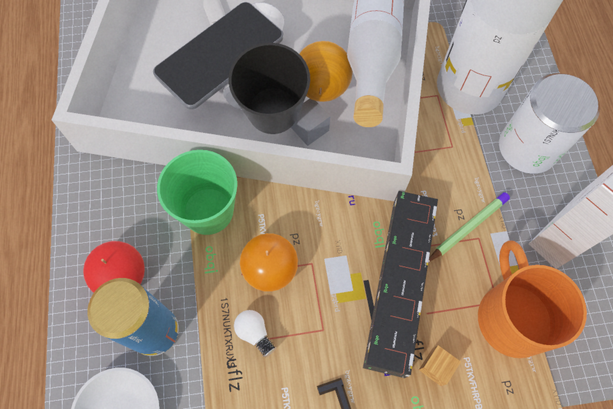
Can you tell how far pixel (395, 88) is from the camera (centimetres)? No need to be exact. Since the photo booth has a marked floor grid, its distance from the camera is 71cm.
71

